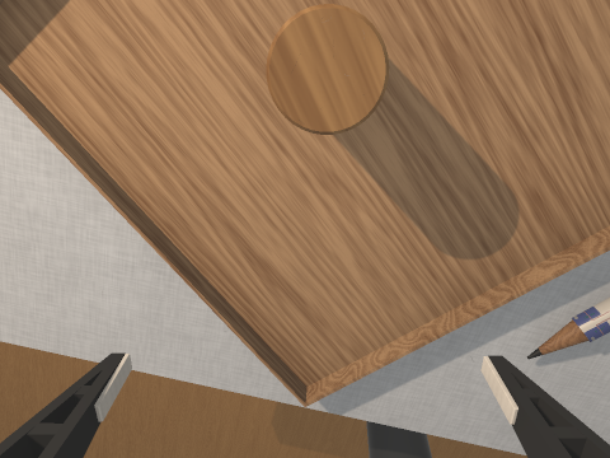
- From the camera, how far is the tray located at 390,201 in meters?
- Roughly 0.25 meters.
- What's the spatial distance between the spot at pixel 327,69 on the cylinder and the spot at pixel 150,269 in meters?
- Roughly 0.187 meters.
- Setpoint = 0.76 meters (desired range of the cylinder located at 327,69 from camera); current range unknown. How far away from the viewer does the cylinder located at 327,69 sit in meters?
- Roughly 0.159 meters.
